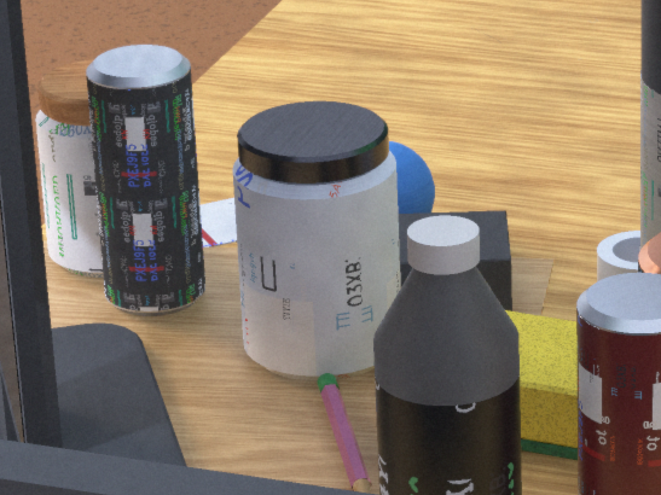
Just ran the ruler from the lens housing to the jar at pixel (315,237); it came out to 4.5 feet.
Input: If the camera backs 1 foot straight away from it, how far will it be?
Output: 5.5 feet
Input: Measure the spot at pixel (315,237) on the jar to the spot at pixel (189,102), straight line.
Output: 0.4 feet
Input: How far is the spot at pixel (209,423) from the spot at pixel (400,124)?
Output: 1.3 feet
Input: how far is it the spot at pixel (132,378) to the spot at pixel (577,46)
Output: 1.7 feet
